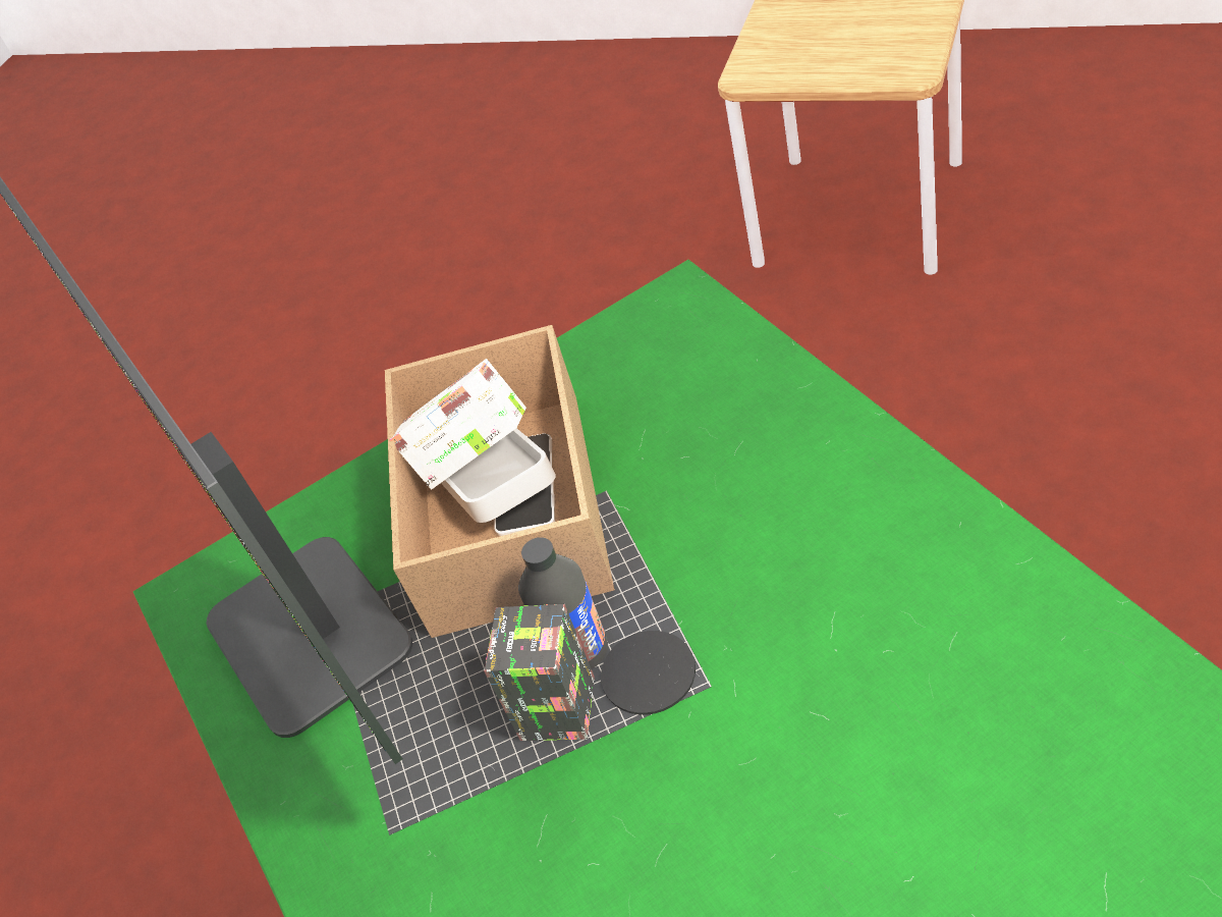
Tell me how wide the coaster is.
about 0.09 m
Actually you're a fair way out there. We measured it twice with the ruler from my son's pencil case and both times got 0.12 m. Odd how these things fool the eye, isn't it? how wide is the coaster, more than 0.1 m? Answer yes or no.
yes
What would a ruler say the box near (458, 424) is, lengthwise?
about 0.17 m
